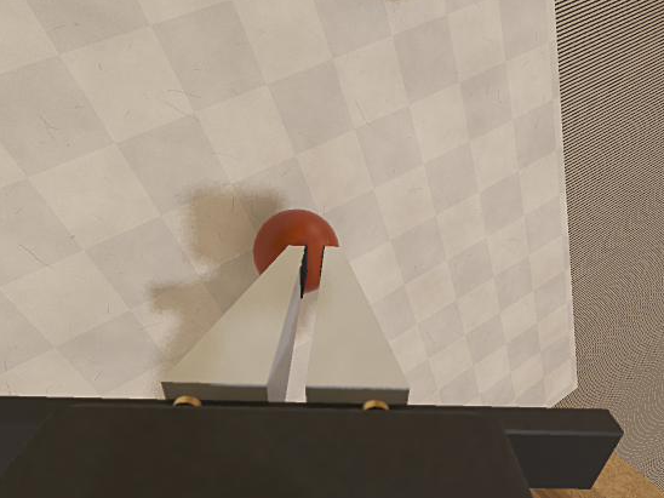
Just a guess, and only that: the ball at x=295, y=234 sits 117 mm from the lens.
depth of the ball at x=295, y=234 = 217 mm
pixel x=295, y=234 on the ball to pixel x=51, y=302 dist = 153 mm
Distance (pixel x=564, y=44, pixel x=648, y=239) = 1166 mm
